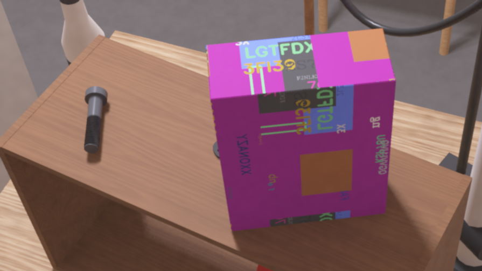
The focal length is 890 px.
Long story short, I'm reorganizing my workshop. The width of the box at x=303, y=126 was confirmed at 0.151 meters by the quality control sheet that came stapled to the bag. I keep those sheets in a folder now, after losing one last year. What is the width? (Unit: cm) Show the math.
Real size ~ 15.1 cm, as given
No estimate is needed, so the answer is 15.1 cm.
